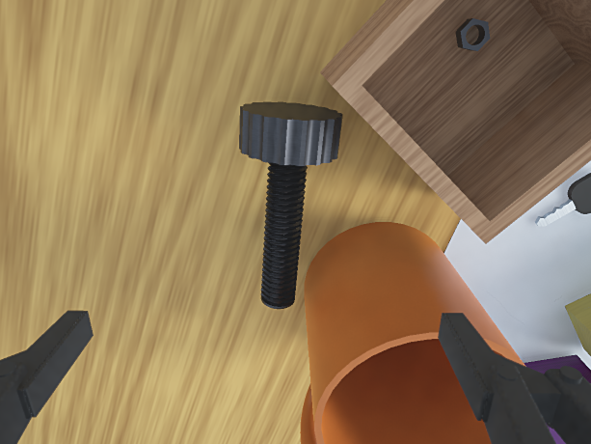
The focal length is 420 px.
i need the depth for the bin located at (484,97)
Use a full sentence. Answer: The range from the camera to the bin located at (484,97) is 21.5 cm.
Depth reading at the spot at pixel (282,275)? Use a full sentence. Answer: The depth of the spot at pixel (282,275) is 22.3 cm.
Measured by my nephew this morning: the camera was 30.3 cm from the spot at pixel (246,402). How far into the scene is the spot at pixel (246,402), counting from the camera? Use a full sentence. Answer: In camera coordinates, the spot at pixel (246,402) has a depth of 30.3 cm.
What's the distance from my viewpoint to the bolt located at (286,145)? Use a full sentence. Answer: The range from the camera to the bolt located at (286,145) is 17.8 cm.
